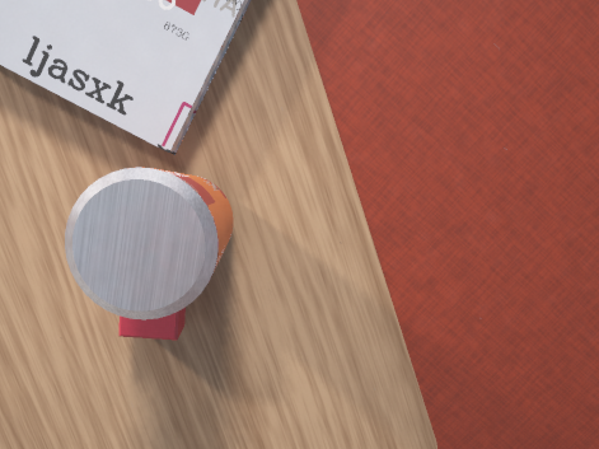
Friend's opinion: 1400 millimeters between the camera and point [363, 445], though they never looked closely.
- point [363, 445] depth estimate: 325 millimeters
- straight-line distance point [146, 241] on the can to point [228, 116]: 148 millimeters
